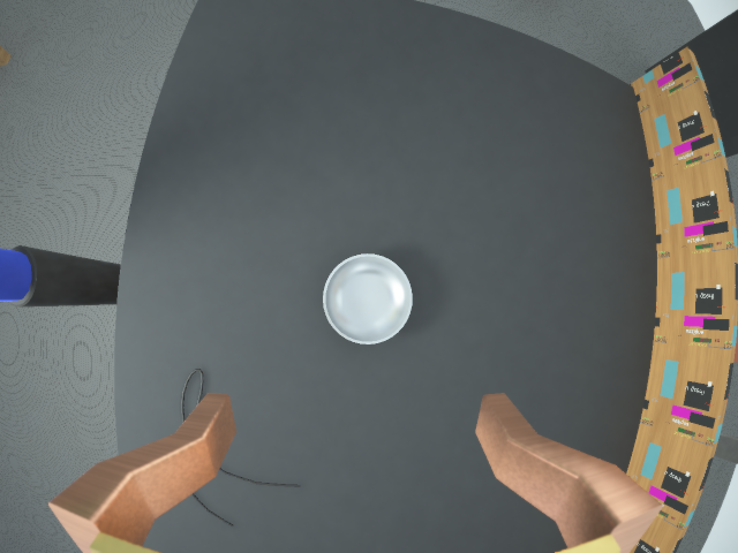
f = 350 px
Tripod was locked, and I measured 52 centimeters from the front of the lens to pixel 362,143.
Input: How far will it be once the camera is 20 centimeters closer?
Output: It works out to 32 centimeters.
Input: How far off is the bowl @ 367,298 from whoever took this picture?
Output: Depth: 50.3 centimeters.
